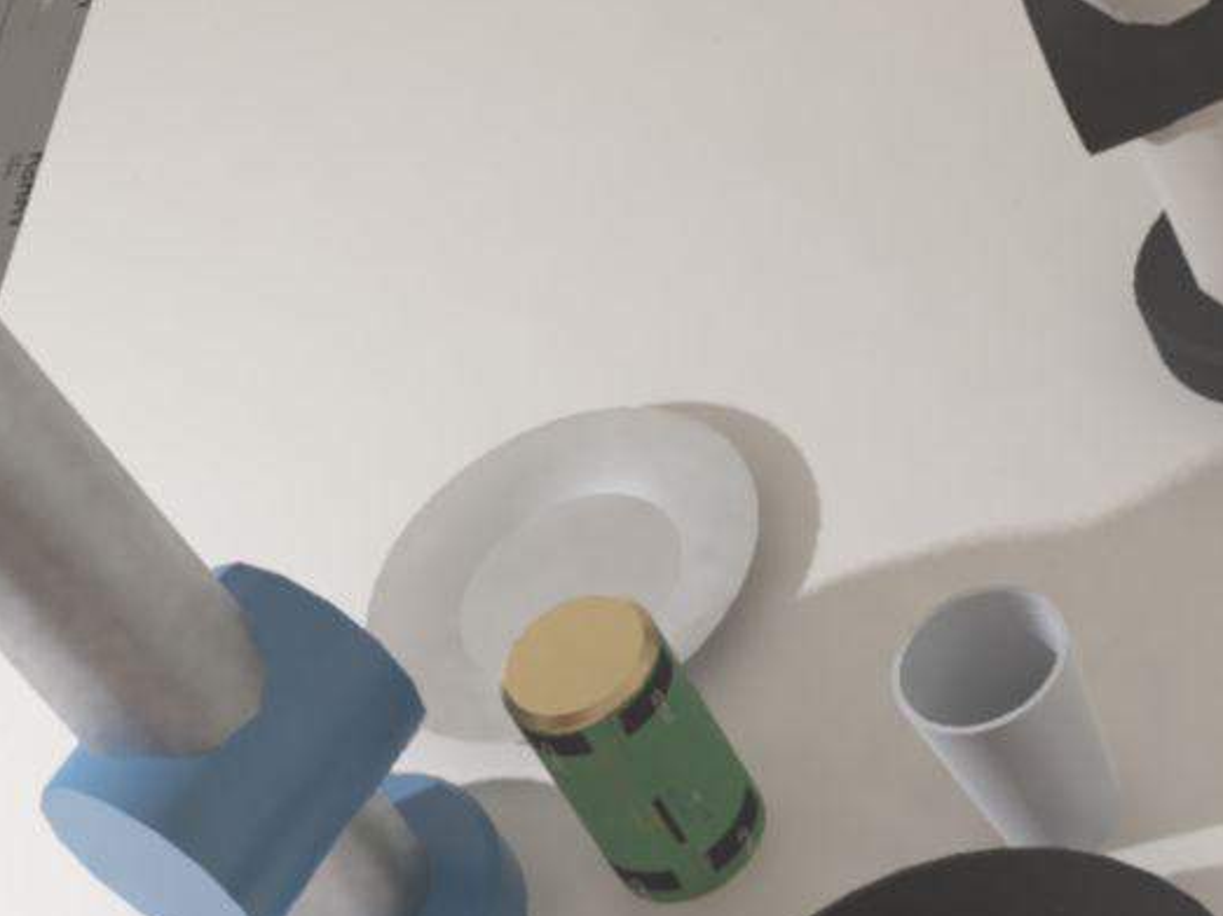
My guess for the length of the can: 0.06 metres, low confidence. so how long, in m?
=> 0.13 metres end to end.
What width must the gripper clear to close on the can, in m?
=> Probably around 0.06 metres.
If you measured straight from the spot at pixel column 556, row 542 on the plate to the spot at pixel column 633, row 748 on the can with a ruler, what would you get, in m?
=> My estimate is 0.24 metres.
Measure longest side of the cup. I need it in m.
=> close to 0.1 metres
